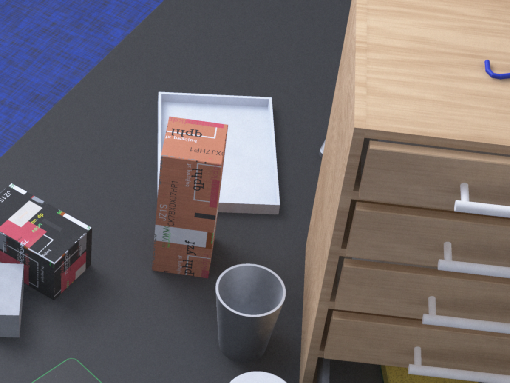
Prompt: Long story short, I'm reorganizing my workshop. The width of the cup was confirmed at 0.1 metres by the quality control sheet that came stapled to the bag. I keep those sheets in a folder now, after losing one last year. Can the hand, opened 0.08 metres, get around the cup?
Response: Nope

